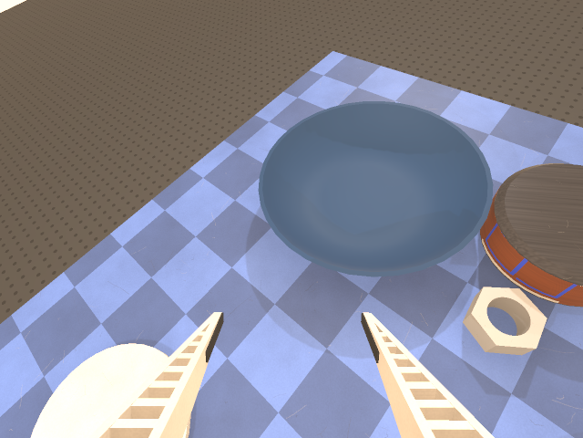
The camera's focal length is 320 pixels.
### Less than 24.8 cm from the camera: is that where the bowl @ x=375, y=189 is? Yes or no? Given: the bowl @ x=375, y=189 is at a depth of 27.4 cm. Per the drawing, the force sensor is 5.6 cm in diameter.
No

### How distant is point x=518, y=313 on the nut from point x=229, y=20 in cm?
293.2 cm

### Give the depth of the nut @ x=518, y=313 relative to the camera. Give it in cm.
19.9 cm

